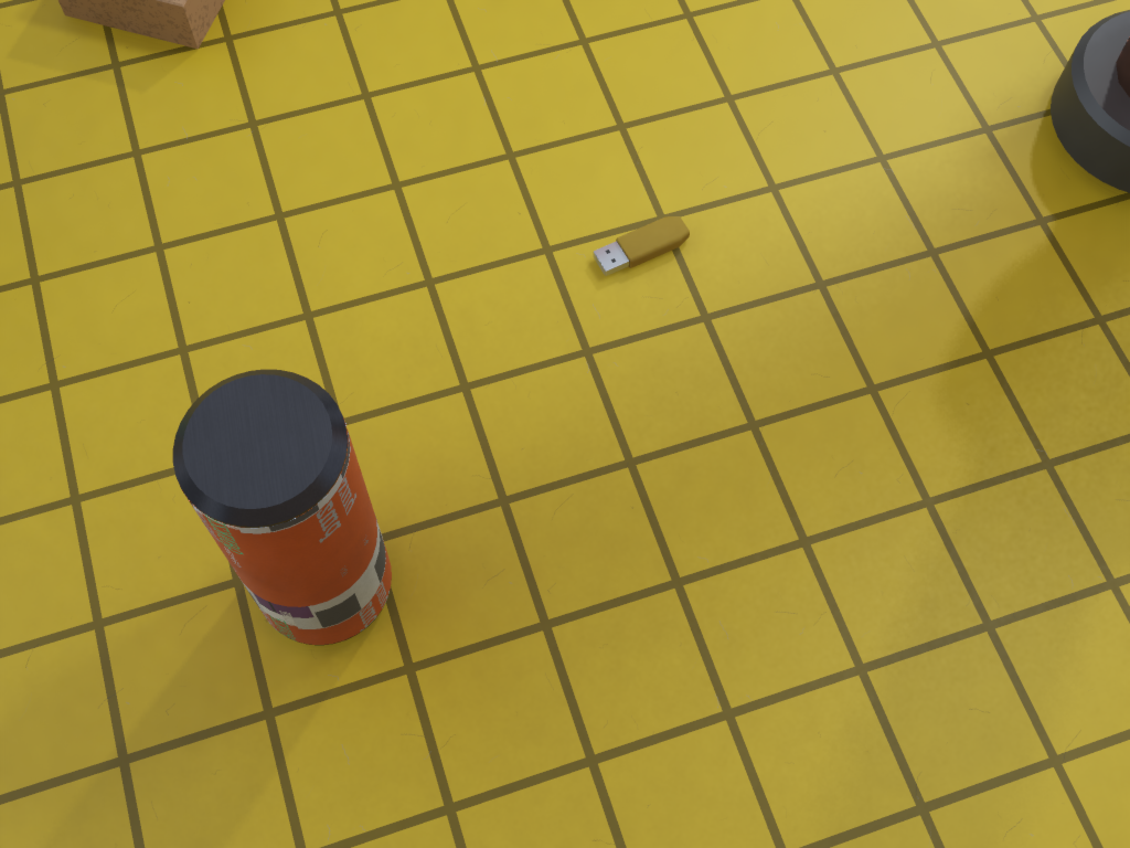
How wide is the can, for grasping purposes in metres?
~0.052 metres
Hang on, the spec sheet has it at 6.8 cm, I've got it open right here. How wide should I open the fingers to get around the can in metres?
0.068 metres
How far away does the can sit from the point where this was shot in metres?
~0.497 metres
